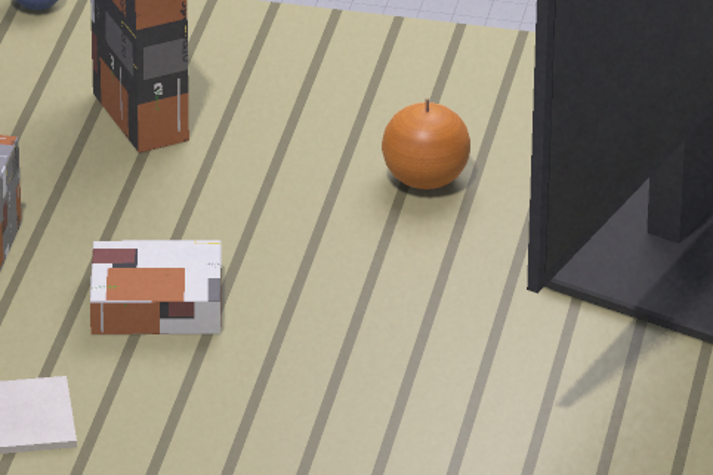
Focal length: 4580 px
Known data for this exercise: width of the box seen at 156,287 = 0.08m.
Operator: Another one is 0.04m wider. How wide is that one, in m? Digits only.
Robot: 0.12
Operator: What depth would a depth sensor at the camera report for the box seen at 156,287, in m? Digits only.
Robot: 2.83
